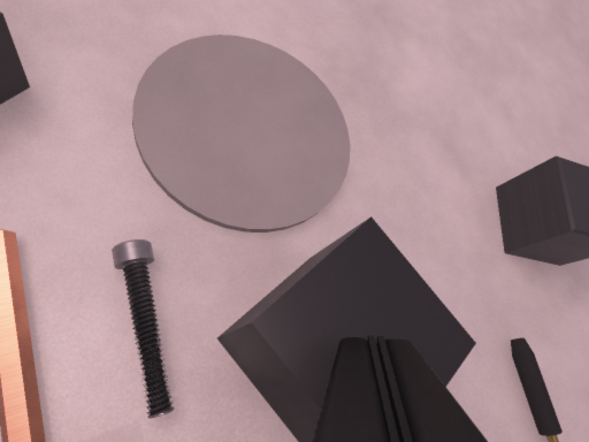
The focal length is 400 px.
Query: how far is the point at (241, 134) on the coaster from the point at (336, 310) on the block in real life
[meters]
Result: Approx. 0.091 metres
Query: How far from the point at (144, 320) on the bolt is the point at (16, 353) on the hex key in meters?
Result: Approx. 0.034 metres
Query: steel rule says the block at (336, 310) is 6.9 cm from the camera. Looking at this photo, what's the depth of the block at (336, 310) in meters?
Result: 0.069 metres
